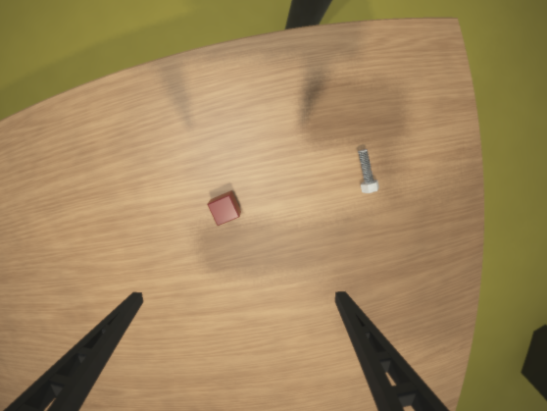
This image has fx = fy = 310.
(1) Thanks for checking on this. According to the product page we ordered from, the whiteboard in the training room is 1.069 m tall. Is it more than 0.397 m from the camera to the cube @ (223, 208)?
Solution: no
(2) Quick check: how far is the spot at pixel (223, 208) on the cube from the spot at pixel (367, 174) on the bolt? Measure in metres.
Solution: approximately 0.136 m
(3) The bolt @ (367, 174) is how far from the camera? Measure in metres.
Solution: approximately 0.286 m
